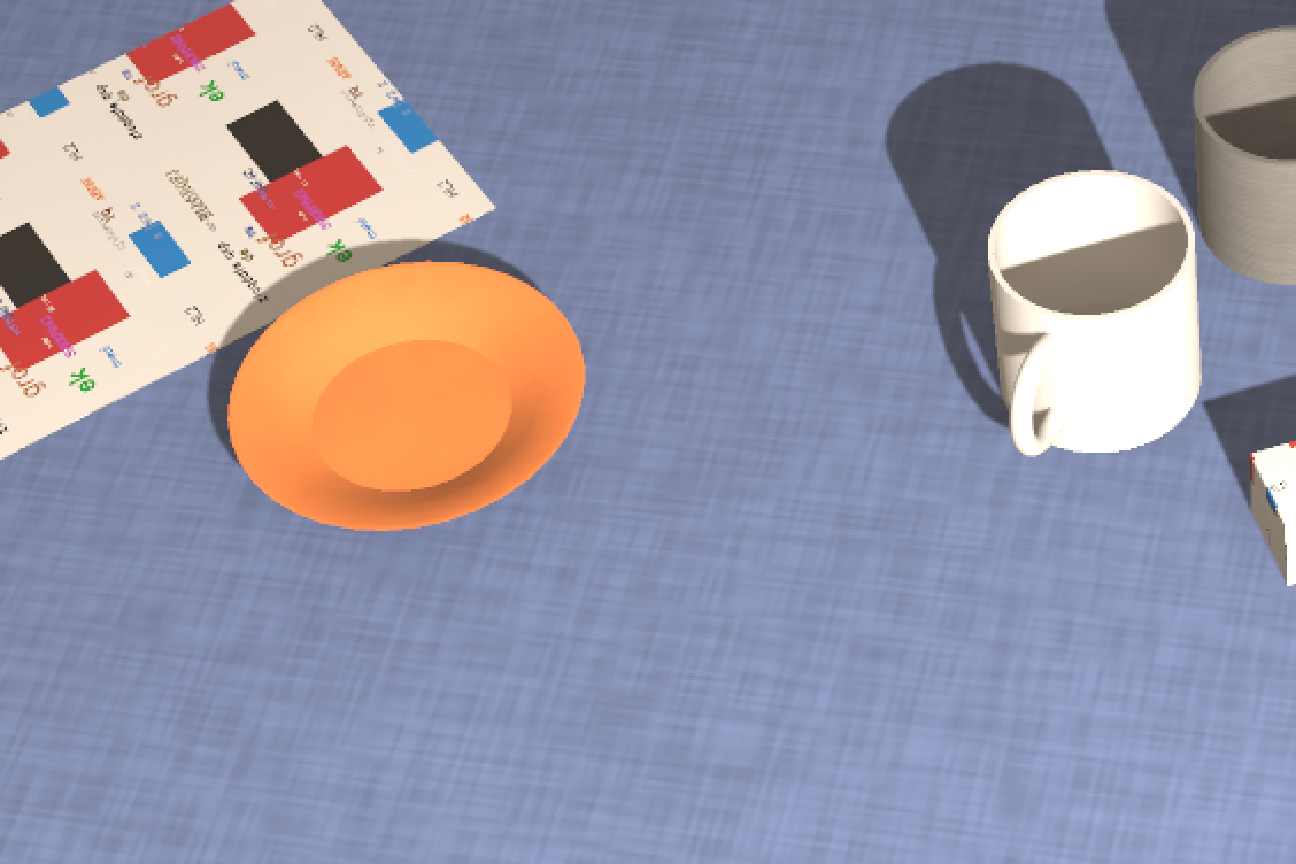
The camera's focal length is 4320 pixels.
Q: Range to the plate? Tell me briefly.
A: 1.98 m.
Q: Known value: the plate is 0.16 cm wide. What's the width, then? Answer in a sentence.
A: 0.16 cm can't be right. It looks like about 0.16 m.
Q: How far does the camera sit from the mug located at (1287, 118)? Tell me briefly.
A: Estimated at 2 m.
